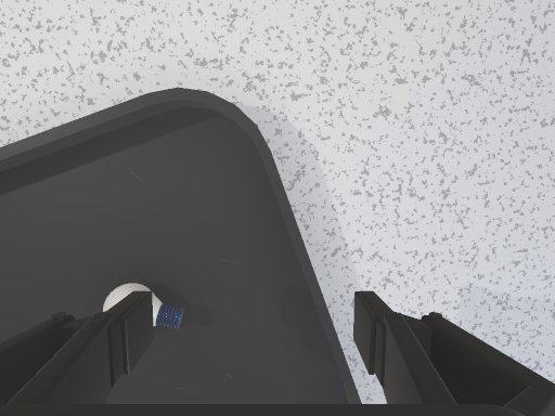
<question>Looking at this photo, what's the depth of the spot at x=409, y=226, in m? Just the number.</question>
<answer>0.242</answer>
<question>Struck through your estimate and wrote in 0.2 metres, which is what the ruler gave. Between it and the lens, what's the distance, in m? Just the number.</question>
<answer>0.2</answer>
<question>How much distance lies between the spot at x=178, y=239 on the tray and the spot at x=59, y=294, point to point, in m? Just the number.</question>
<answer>0.073</answer>
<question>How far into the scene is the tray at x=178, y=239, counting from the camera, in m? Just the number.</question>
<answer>0.191</answer>
